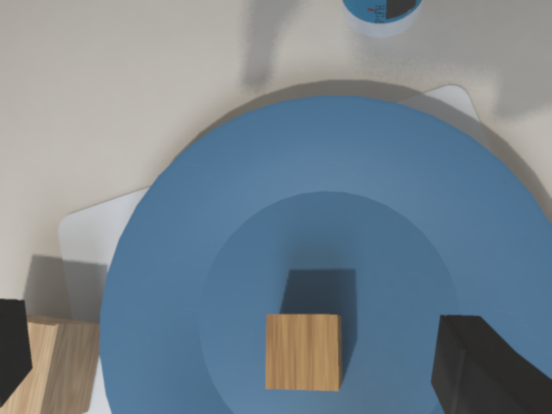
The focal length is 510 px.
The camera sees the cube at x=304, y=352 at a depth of 23.9 cm.
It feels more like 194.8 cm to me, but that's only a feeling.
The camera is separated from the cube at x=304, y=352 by 23.9 cm.
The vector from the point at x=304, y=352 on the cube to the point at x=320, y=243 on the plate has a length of 6.7 cm.
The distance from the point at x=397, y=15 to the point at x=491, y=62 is 6.2 cm.
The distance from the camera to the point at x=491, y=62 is 29.7 cm.
